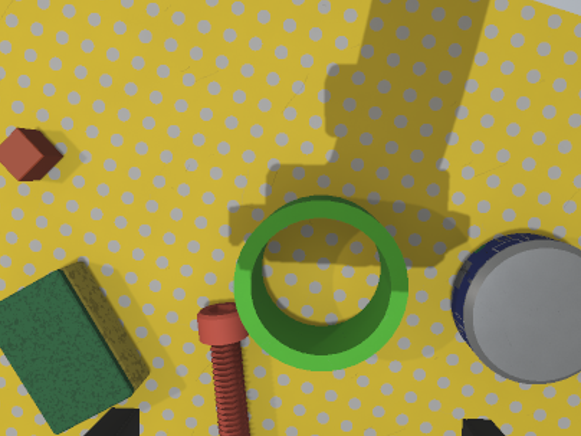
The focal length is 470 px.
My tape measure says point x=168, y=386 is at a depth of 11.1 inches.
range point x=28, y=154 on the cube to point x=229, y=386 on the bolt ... 6.4 inches
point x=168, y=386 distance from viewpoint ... 11.1 inches
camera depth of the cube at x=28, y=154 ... 9.9 inches
